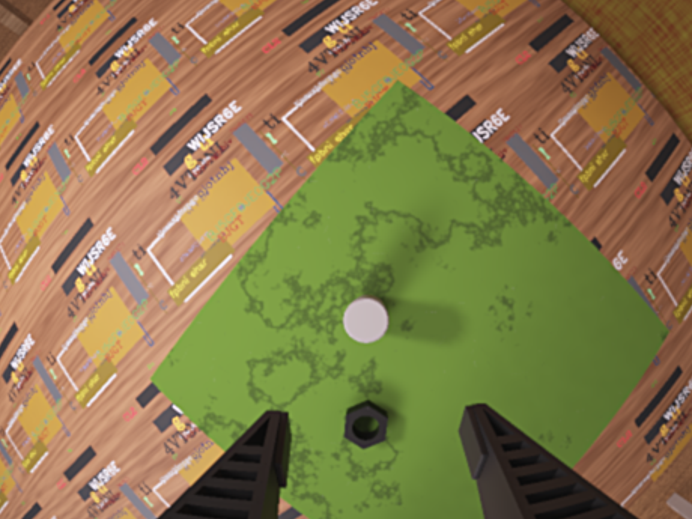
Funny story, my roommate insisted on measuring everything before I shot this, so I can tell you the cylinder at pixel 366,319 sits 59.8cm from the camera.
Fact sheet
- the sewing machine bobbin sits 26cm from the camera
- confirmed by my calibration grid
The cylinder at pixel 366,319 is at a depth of 59.8cm.
